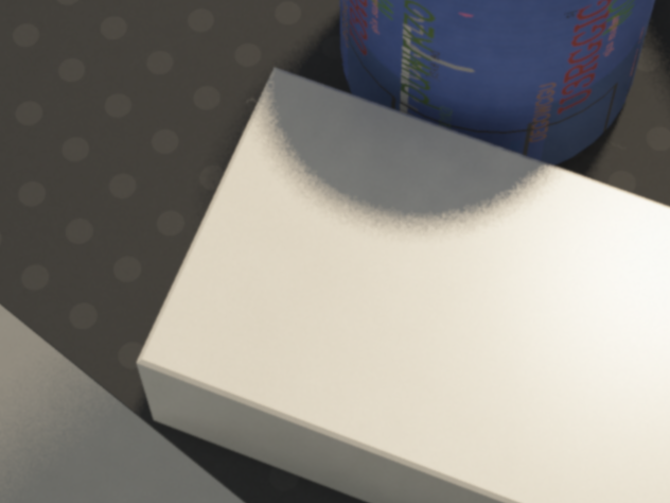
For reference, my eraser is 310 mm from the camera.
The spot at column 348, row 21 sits 382 mm from the camera.
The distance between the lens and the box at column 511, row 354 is 353 mm.
